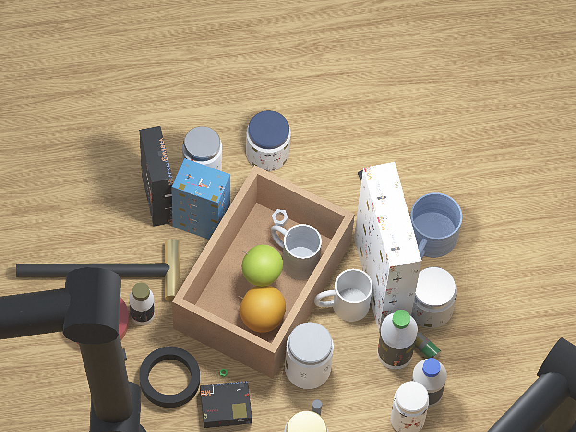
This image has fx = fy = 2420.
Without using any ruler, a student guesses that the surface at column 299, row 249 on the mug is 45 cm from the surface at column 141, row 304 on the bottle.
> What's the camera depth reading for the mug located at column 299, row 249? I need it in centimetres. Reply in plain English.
434 cm or so.
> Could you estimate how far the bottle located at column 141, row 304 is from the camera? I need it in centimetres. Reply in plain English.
About 420 cm.
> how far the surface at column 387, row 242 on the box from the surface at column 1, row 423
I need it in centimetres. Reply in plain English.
Close to 75 cm.
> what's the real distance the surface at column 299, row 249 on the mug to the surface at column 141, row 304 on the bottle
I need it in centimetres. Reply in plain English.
The distance is about 32 cm.
